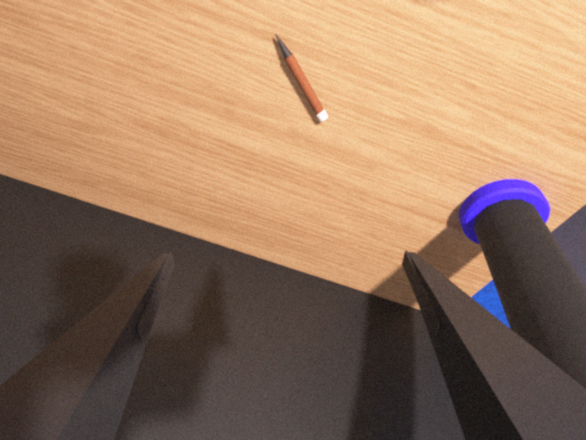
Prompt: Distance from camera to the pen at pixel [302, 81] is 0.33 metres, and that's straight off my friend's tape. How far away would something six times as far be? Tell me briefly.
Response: It works out to 1.98 metres.

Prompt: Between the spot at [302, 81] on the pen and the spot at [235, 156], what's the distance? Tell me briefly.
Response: Straight line: 0.127 metres.

